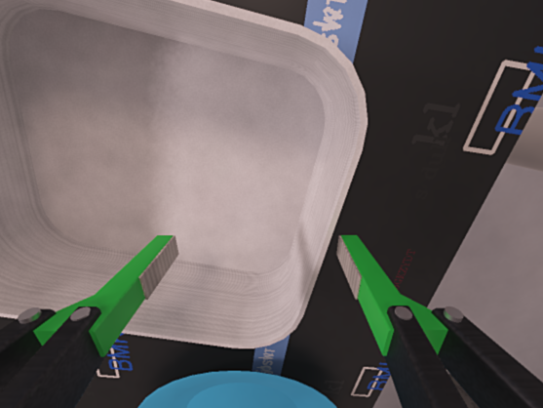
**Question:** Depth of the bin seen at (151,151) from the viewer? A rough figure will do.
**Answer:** 0.16 m.

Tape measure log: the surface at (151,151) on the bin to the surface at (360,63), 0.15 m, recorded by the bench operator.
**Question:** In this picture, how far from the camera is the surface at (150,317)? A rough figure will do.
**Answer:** 0.14 m.

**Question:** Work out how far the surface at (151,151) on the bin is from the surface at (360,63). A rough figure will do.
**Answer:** 0.15 m.

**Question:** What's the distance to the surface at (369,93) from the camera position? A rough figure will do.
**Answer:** 0.15 m.

